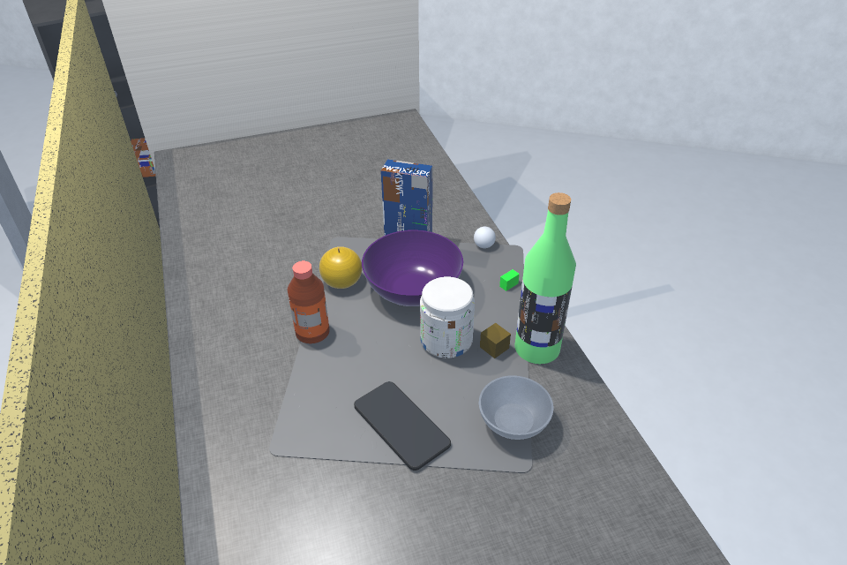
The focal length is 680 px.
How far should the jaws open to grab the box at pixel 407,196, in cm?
9.4
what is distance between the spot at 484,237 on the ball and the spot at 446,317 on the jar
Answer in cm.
29.8
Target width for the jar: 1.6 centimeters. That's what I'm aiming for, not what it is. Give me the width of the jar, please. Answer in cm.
8.4
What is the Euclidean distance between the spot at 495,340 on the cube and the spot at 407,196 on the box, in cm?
32
